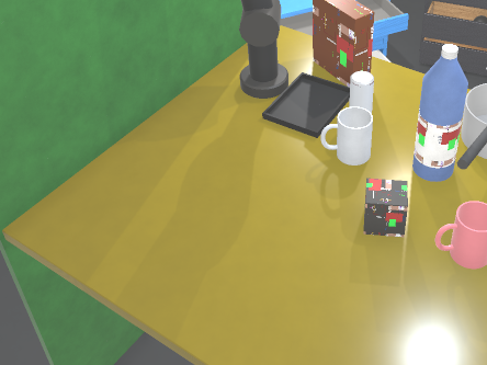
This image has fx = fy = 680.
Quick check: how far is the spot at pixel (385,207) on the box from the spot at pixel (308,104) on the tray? Approx. 0.45 m.
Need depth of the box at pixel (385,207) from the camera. Approx. 1.28 m.
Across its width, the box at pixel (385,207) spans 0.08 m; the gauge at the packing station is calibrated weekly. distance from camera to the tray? Approx. 1.71 m.
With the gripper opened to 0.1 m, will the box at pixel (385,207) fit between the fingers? Yes.
